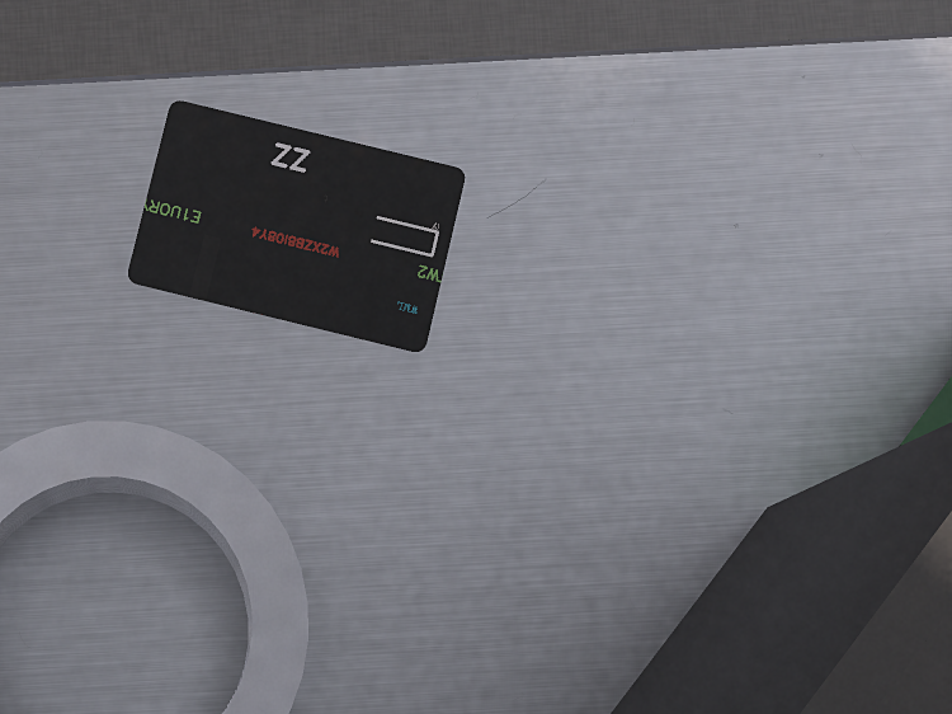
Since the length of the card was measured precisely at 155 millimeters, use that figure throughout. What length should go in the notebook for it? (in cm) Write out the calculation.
Real size ≈ 15.5 cm (given)
There's nothing to calculate: the length is 15.5 cm.
